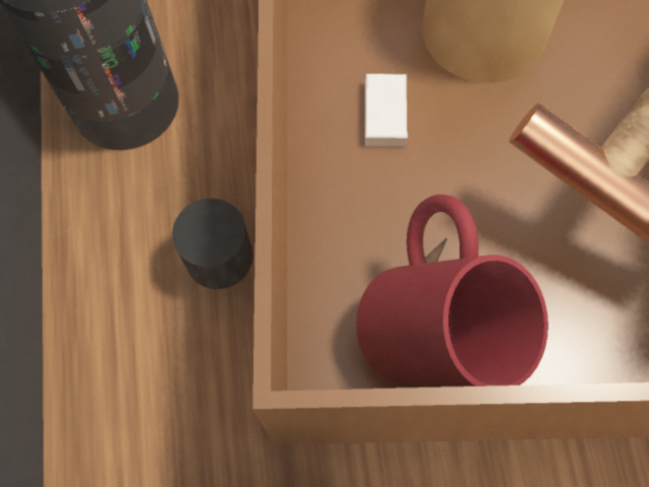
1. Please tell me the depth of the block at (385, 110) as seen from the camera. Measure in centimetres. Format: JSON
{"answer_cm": 54.7}
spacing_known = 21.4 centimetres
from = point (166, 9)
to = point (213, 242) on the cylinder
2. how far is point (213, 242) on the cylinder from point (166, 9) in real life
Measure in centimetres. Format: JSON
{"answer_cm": 21.4}
